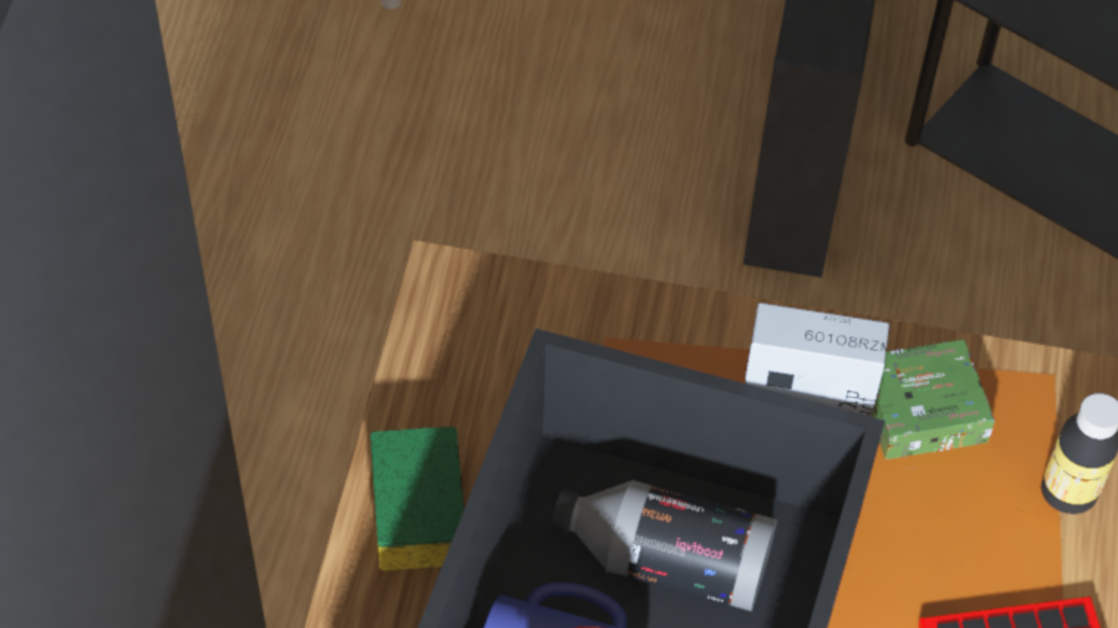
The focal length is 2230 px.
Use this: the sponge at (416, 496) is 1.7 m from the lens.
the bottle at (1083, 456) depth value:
1.7 m
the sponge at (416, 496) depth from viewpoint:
1.7 m
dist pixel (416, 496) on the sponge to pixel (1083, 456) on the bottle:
0.51 m
